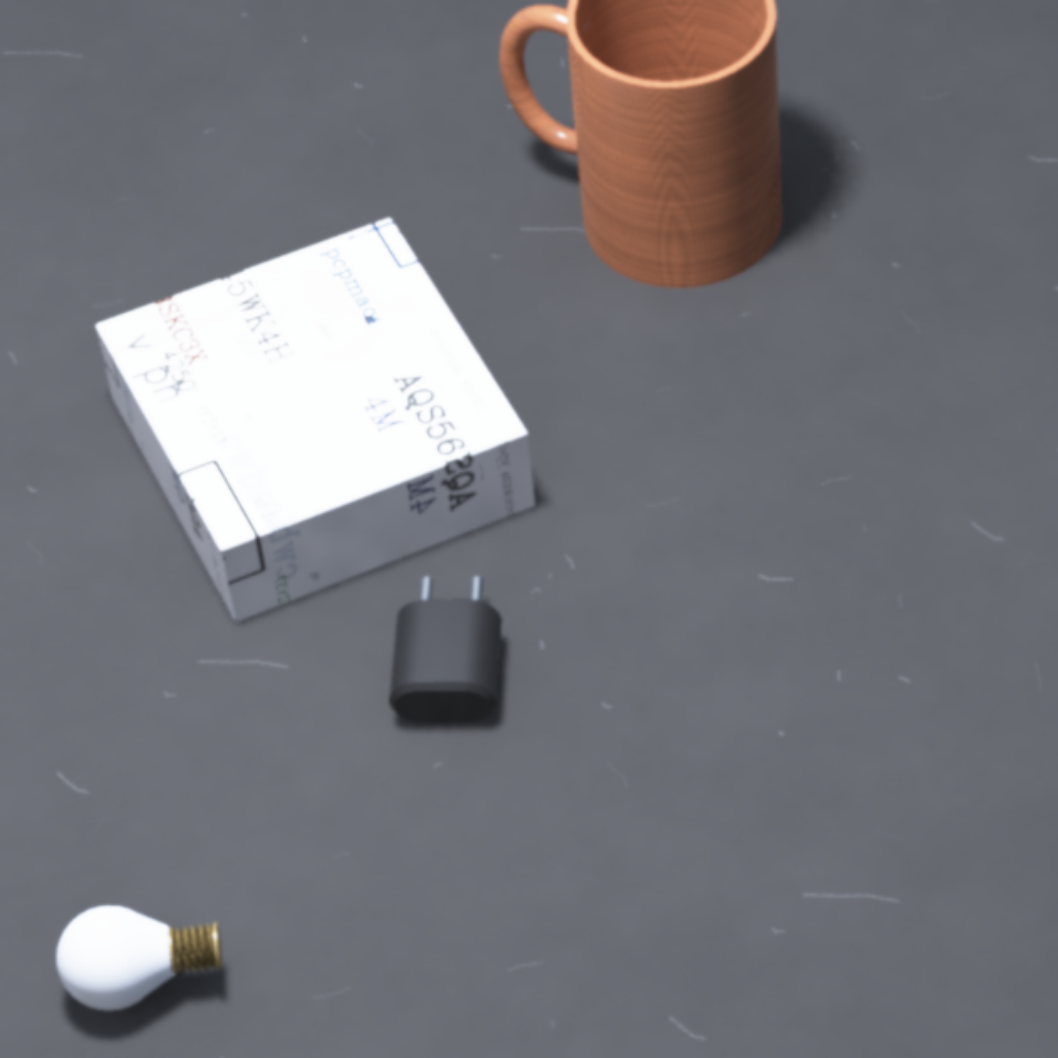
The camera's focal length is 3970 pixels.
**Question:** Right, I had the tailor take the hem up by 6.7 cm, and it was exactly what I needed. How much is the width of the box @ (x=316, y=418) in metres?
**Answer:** 0.13 m

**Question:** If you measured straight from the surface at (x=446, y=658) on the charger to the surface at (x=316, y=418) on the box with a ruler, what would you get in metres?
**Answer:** 0.12 m

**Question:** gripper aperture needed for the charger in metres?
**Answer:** 0.04 m

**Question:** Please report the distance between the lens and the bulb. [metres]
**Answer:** 1.37 m

